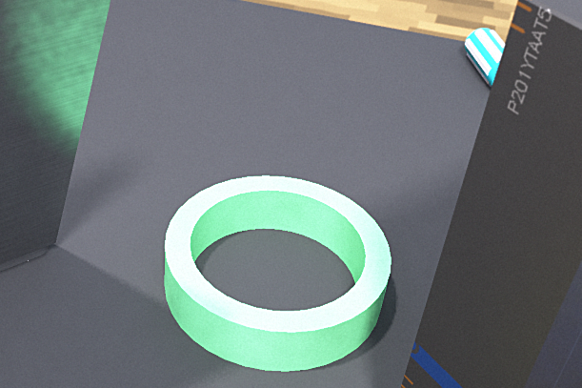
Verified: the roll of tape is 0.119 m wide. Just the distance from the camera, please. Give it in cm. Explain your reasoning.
Physical size ≈ 11.9 cm (given)
Edges: (165, 274), (389, 274)
Apparent size = 389 - 165 = 224 px
Focal length ≈ 840 px
Depth = focal length * physical size / apparent size = 840 * 11.9 / 224 = 44.6 cm
